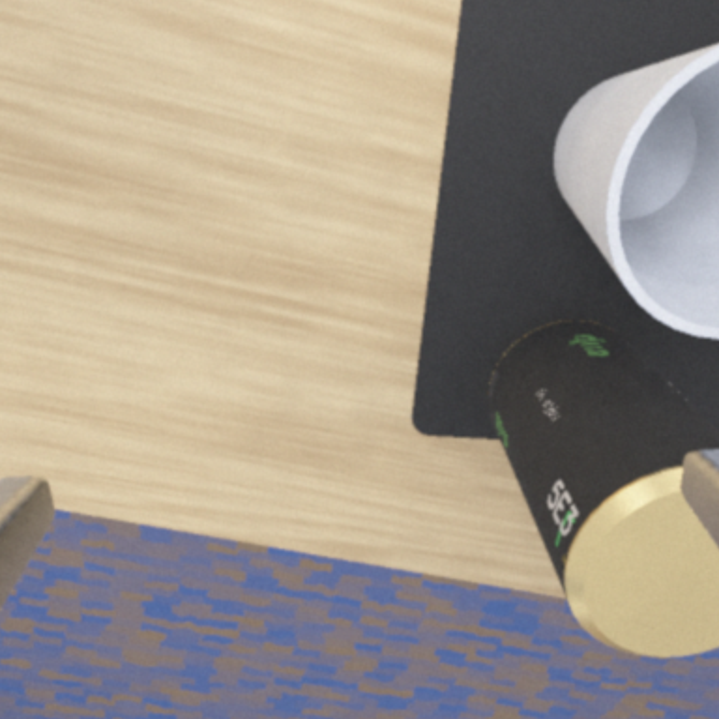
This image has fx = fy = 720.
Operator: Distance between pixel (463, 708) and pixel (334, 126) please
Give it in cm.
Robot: 151.3 centimetres
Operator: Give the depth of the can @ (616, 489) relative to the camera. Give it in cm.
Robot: 19 centimetres
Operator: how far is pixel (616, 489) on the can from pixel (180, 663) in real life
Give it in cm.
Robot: 144.2 centimetres
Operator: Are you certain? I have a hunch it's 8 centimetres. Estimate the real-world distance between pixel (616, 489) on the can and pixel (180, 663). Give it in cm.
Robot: 144.2 centimetres
